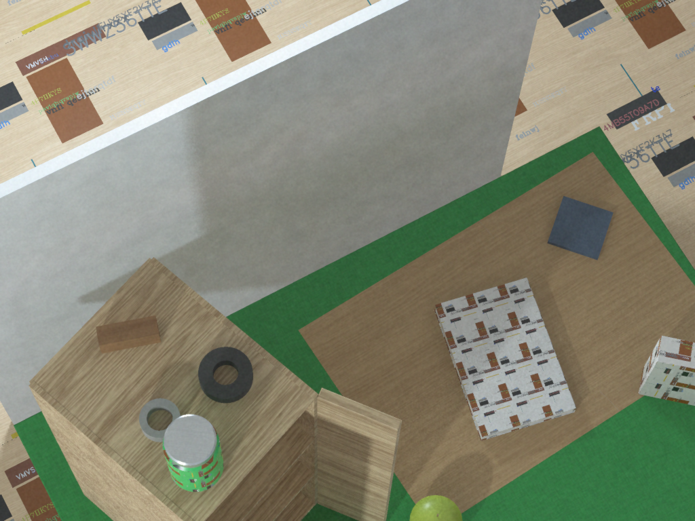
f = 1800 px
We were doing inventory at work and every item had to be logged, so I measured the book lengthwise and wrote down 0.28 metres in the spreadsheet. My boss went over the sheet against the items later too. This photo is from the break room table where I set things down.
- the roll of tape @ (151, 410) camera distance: 2.68 metres.
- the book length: 0.28 metres.
